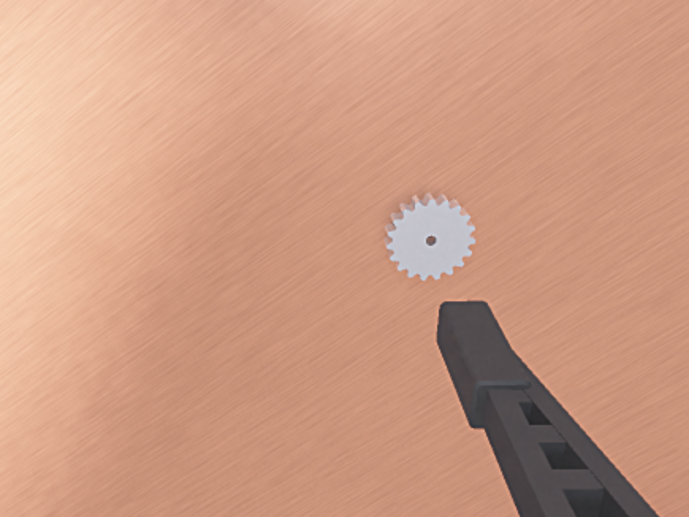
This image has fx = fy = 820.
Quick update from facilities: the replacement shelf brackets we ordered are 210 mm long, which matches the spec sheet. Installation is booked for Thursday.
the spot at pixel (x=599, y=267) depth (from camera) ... 462 mm
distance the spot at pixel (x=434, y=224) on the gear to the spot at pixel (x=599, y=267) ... 98 mm
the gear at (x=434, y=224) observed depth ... 429 mm
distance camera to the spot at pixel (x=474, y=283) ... 457 mm
